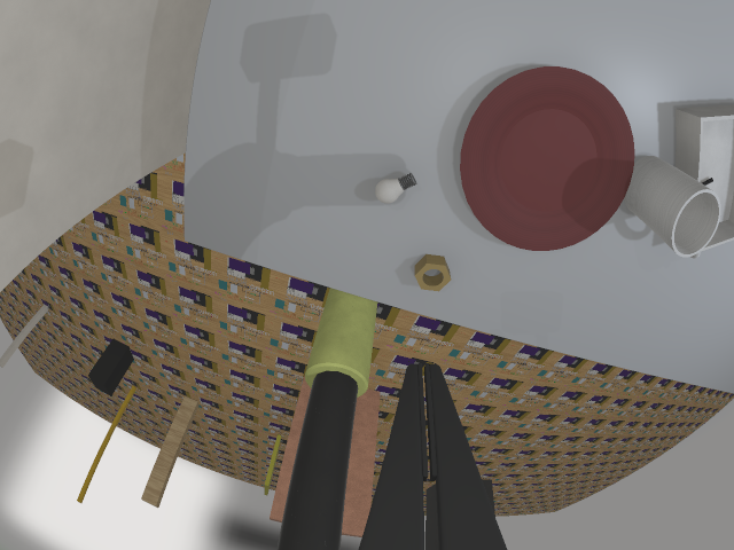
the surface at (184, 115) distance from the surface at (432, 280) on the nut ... 52.6cm.
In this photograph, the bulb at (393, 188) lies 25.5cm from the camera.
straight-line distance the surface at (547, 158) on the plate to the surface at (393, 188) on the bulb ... 13.6cm.
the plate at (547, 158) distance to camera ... 23.4cm.
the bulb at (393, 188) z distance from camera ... 25.5cm.
